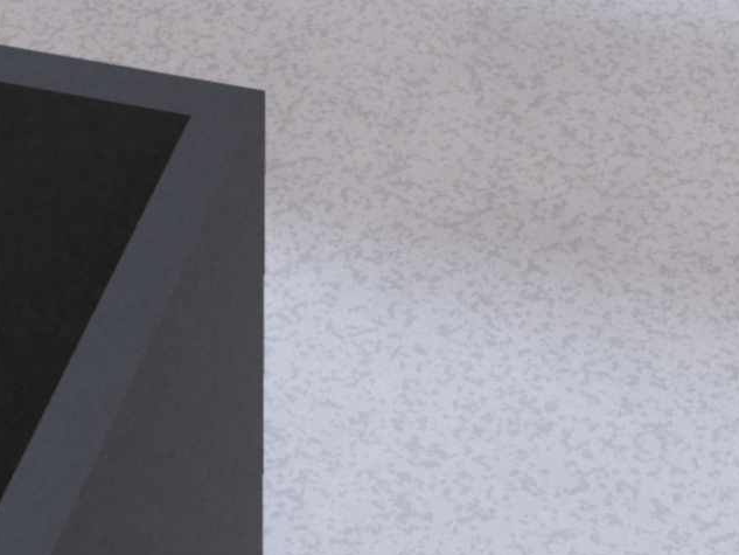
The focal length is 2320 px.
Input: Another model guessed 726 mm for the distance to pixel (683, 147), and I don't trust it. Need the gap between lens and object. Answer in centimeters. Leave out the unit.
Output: 51.9
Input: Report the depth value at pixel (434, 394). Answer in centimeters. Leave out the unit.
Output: 45.8
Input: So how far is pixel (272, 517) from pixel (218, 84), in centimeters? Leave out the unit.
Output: 12.3
